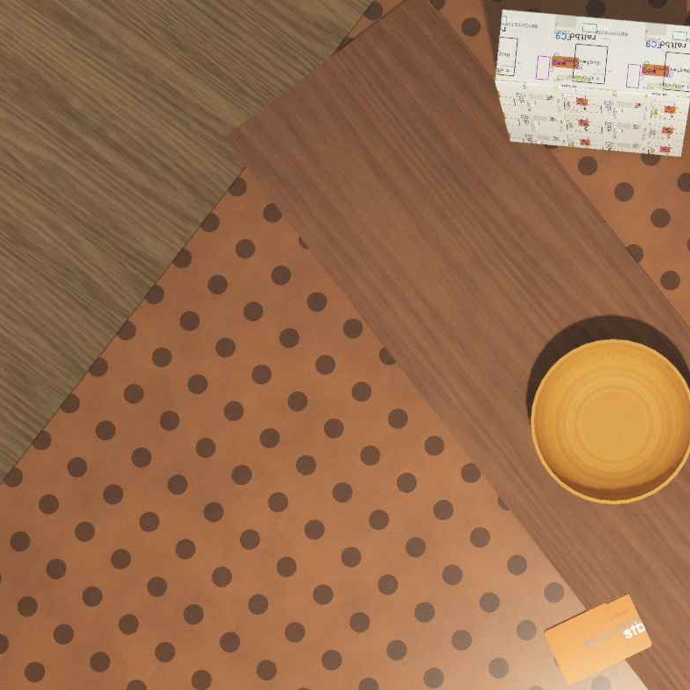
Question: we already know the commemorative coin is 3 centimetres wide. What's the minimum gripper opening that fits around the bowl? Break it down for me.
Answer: Depth ~ 163.1 cm
Edges: (555, 363), (671, 479)
Span in the image = sqrt((671 - 555)**2 + (479 - 363)**2) = 164 px
Focal length ~ 1780 px
Real span = depth * span in the image / focal length = 163.1 * 164 / 1780 = 15.0 cm
